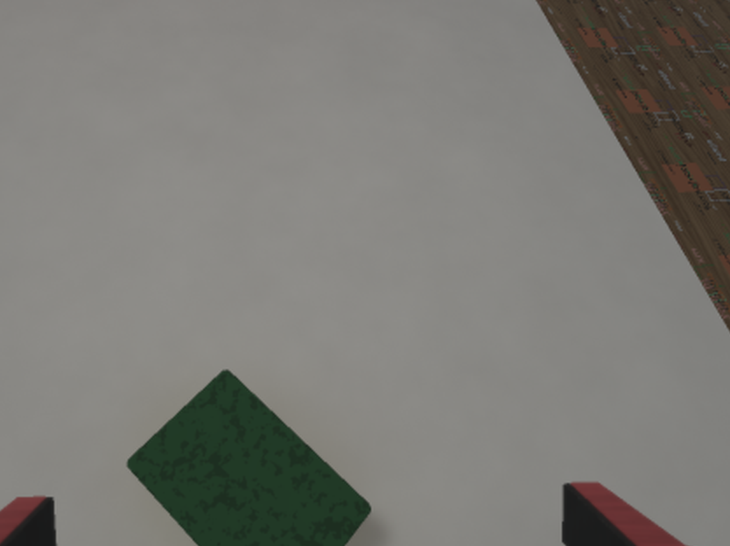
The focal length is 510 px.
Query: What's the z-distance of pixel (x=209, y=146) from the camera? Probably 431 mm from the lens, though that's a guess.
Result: 332 mm.
